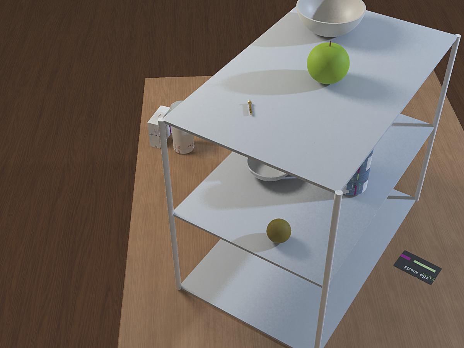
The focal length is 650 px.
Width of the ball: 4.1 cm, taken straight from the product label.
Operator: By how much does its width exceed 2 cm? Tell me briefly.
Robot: That comes to 2.1 cm.
